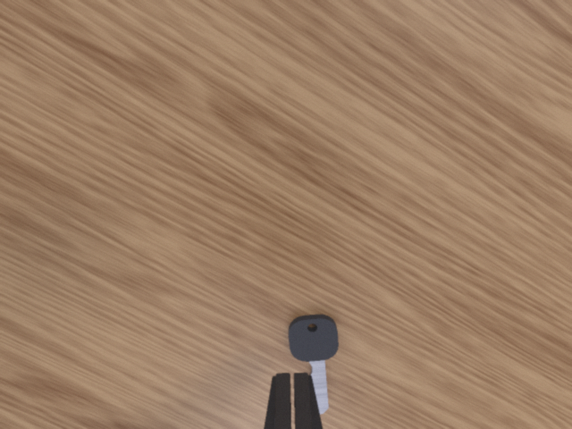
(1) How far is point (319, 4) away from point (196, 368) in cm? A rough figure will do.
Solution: 15 cm
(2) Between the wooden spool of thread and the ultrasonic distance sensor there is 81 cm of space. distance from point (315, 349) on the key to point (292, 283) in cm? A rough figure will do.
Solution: 3 cm
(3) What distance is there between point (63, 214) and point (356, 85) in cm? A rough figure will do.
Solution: 12 cm
